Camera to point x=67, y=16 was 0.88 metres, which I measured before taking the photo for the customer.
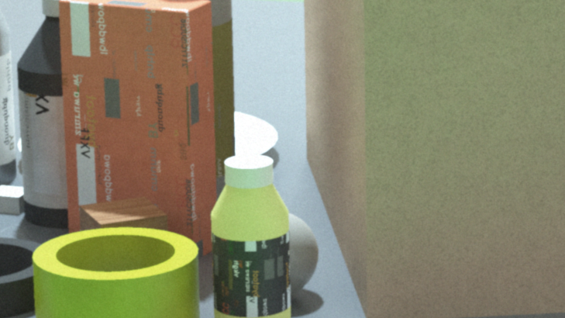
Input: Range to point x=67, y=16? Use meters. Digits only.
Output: 0.88
